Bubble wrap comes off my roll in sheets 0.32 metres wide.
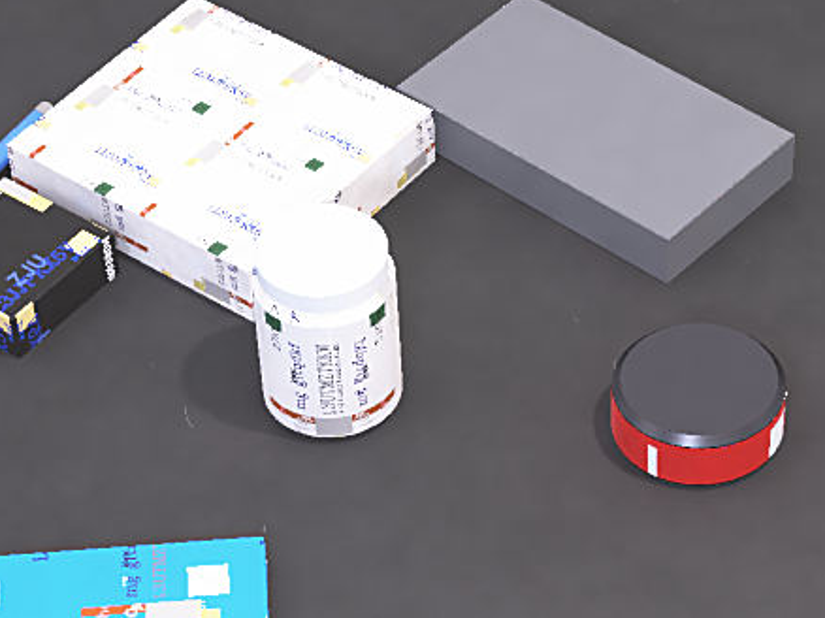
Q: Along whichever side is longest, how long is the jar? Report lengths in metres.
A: 0.11 metres
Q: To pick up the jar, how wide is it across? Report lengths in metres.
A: 0.07 metres
